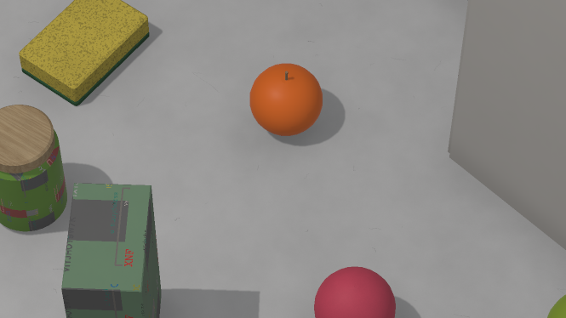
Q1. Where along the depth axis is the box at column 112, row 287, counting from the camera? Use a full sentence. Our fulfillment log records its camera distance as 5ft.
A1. The box at column 112, row 287 sits 5ft from the camera.

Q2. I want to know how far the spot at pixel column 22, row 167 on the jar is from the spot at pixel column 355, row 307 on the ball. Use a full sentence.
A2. In the real scene, the spot at pixel column 22, row 167 on the jar and the spot at pixel column 355, row 307 on the ball are separated by 1.1ft, point to point.

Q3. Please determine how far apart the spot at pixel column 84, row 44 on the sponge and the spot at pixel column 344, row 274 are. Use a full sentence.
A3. The Euclidean distance from the spot at pixel column 84, row 44 on the sponge to the spot at pixel column 344, row 274 measures 1.3ft.

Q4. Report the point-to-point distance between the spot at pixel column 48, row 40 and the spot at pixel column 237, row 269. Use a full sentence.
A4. Taking depth into account, the spot at pixel column 48, row 40 and the spot at pixel column 237, row 269 are 1ft apart.

